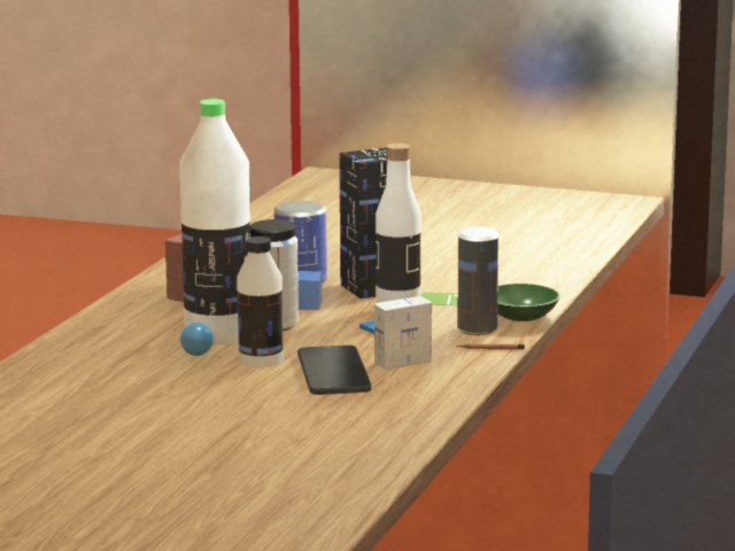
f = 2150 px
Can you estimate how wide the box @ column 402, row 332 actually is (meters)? 0.07
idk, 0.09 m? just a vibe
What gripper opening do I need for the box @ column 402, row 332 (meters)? 0.07
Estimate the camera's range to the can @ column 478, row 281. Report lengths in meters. 2.78
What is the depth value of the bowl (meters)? 2.91
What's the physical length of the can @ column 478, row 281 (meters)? 0.14
